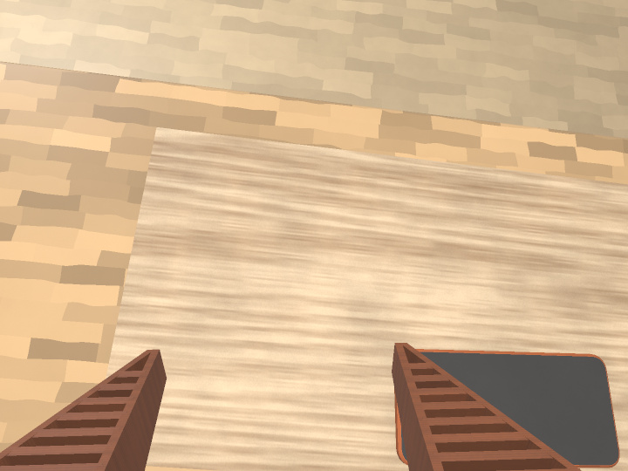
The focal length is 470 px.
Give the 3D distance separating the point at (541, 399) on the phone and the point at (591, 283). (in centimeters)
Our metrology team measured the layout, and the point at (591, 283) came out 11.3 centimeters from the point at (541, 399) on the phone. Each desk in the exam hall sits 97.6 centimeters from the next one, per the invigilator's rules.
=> 11.3 centimeters
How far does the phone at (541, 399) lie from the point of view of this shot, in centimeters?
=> About 35.7 centimeters
